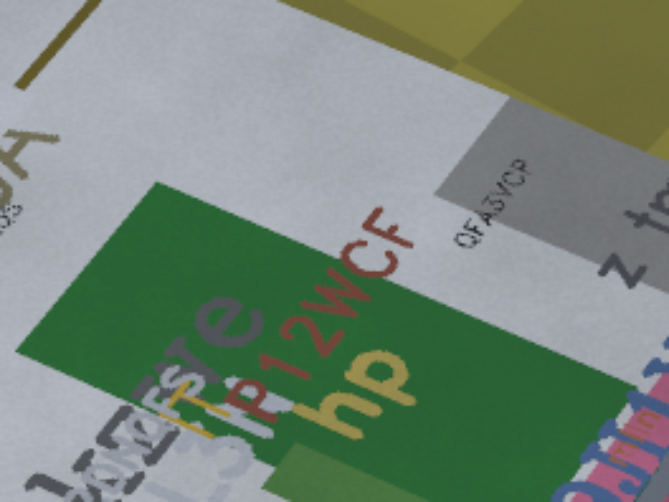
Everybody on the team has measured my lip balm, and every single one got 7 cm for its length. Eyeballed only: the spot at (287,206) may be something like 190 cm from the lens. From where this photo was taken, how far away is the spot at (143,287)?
Around 78.5 cm
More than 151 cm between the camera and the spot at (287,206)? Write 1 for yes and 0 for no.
0
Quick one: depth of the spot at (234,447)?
Around 76.4 cm
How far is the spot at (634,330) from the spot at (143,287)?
Around 7 cm
